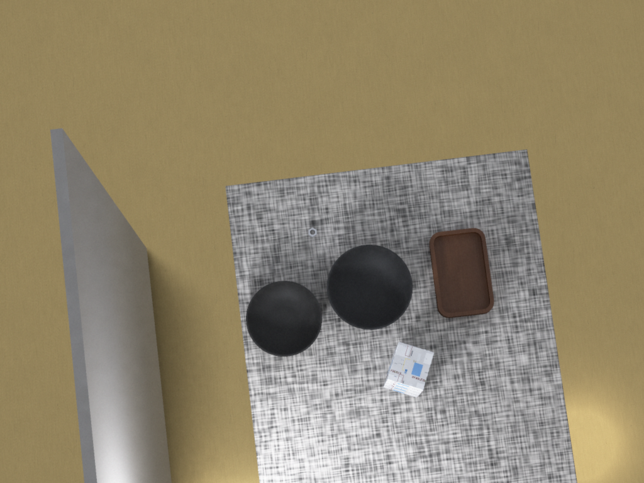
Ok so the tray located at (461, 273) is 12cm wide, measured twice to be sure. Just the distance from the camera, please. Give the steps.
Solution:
True span = 12.0 cm (your figure)
Opposite edges: (433, 276), (489, 269)
Span in pixels = √((489 - 433)² + (276 - 269)²) = 56 px
Focal length ≈ 1520 px
Depth = focal length · true span / span in pixels = 1520 · 12.0 / 56 = 325.7 cm
